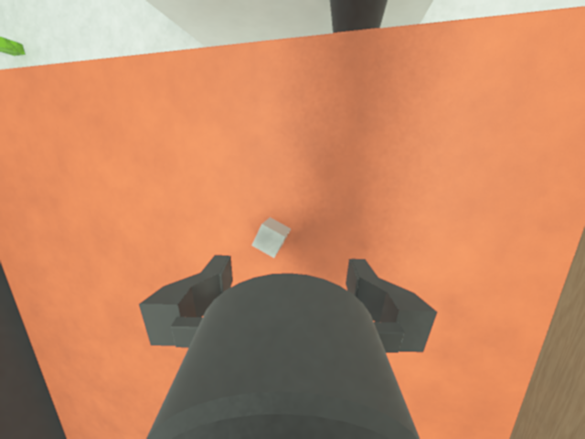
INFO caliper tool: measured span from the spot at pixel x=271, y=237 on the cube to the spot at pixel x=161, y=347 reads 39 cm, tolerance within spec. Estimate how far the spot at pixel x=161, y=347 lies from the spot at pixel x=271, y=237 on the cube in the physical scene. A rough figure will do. 39 cm.
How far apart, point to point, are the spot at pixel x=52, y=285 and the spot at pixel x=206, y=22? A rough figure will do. 116 cm.
